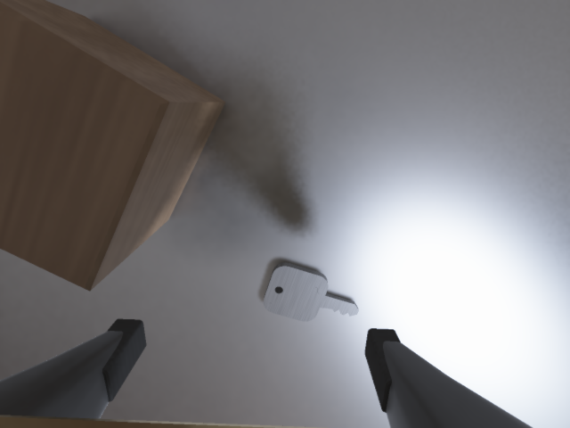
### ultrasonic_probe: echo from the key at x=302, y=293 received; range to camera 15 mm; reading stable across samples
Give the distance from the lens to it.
Roughly 14.7 cm. The 15 mm figure must have the wrong number or unit.

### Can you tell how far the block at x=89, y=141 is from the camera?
7.1 cm

